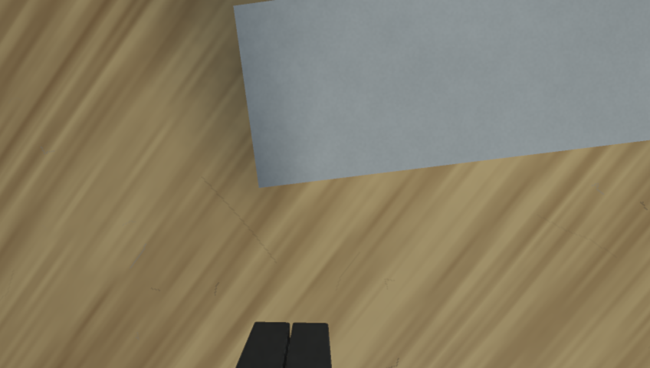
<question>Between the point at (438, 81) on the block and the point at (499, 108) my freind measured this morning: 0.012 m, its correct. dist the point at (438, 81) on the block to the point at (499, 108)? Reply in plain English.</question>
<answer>The direct distance between the point at (438, 81) on the block and the point at (499, 108) works out to 0.012 m.</answer>
